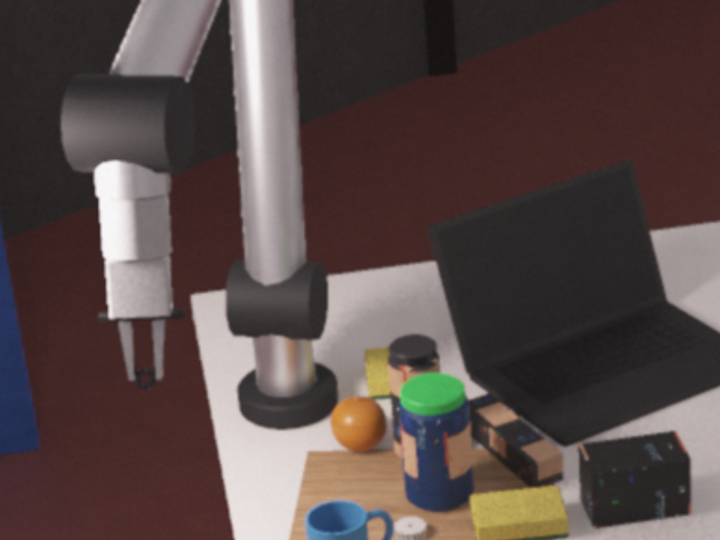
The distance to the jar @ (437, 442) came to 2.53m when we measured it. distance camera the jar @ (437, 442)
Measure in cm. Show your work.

Distance from the camera = 253.0 cm, as given
No estimate is needed, so the answer is 253.0 cm.
